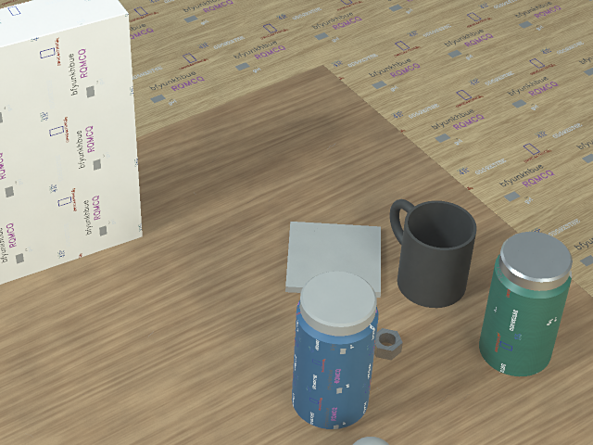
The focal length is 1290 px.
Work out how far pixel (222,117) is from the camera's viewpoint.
147.4 cm

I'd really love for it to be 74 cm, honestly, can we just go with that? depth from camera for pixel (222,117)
147.4 cm

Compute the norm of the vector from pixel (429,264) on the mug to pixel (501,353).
11 cm

